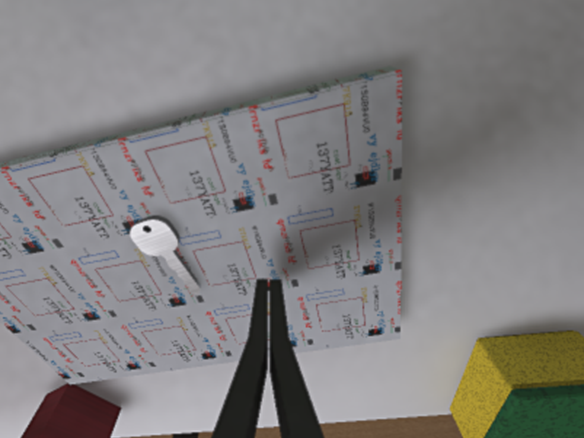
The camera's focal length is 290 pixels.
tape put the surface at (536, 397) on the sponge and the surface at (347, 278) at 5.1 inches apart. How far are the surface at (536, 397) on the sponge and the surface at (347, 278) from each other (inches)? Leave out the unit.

5.1

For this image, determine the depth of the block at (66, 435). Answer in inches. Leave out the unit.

7.9

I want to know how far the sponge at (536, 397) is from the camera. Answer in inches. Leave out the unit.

7.2

